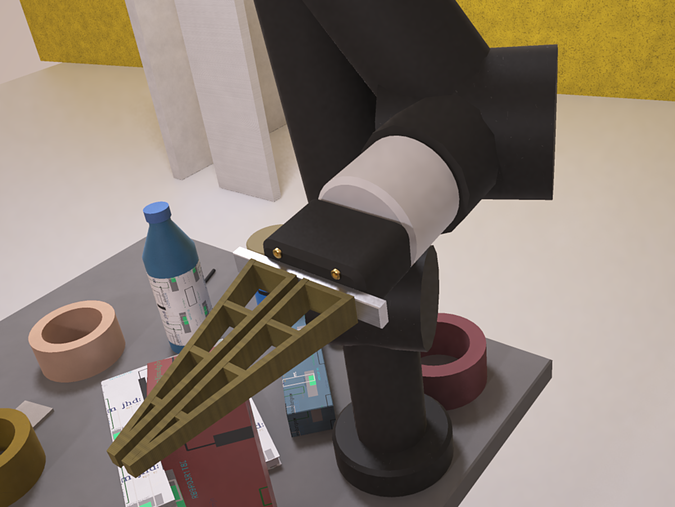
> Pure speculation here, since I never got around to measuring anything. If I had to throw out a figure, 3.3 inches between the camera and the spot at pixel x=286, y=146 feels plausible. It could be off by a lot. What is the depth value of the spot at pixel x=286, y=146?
125.7 inches
